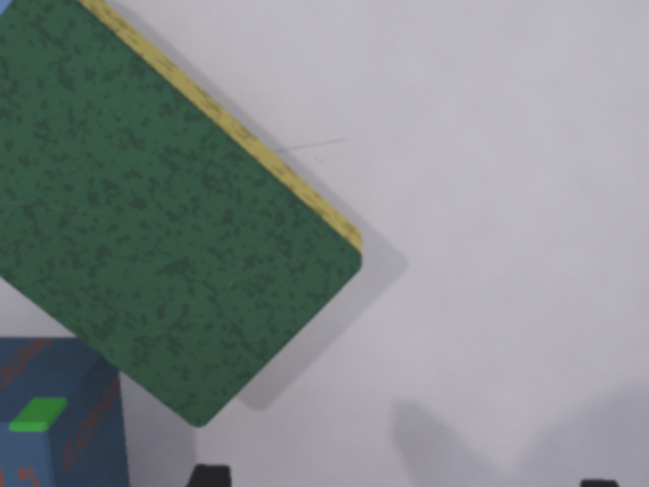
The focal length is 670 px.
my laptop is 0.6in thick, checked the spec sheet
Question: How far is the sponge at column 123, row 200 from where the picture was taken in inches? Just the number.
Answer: 6.3

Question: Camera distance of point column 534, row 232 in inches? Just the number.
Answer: 7.2

